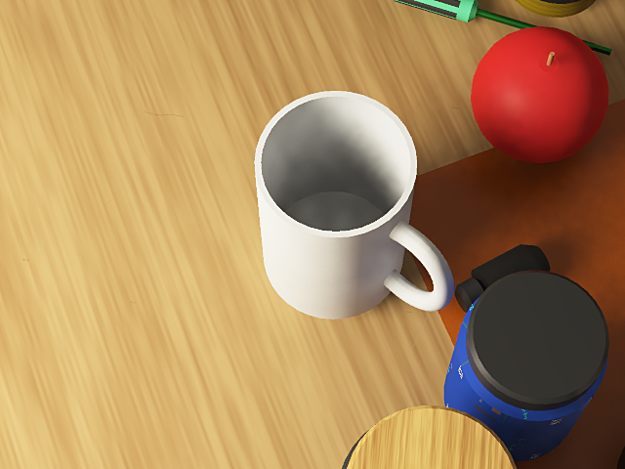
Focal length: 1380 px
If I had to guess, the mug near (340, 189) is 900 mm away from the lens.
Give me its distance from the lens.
~756 mm
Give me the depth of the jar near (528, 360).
~616 mm
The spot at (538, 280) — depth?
~630 mm
